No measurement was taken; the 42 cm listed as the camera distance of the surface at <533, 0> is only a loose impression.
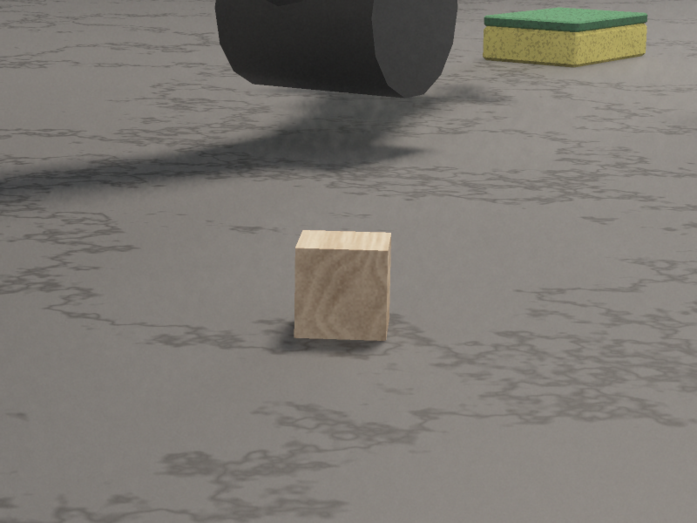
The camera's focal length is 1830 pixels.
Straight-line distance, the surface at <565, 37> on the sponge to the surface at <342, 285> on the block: 64 cm.
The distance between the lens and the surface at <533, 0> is 158 cm.
